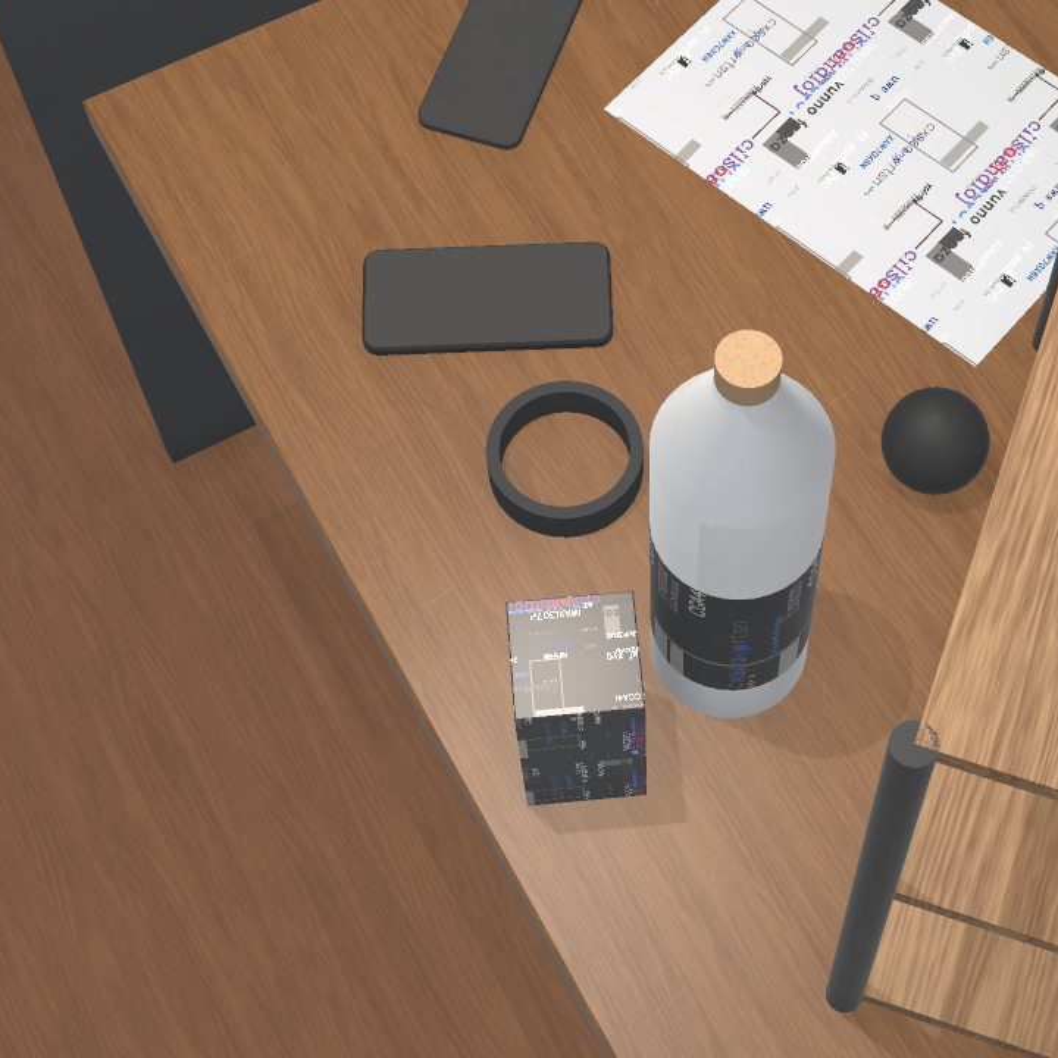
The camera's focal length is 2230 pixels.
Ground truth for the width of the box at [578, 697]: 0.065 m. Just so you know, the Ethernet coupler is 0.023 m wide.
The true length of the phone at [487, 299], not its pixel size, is 0.15 m.
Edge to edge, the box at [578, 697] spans 0.065 m.
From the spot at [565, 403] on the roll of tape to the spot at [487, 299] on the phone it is 0.089 m.
